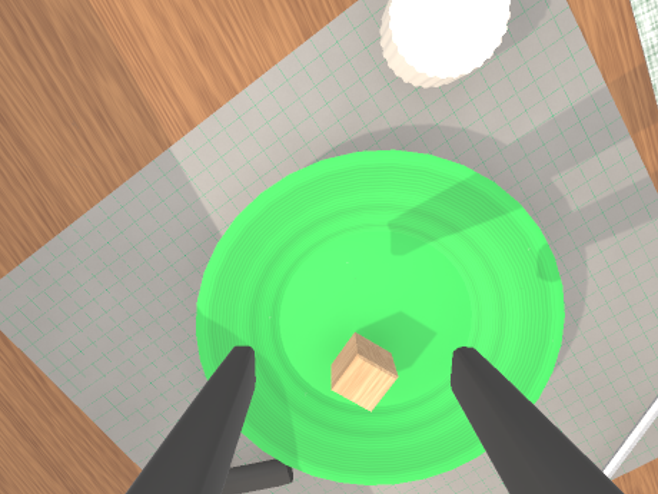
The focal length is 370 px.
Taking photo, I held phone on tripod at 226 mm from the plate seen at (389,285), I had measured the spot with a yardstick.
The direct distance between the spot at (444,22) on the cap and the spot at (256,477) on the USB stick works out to 291 mm.
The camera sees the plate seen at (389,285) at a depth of 226 mm.
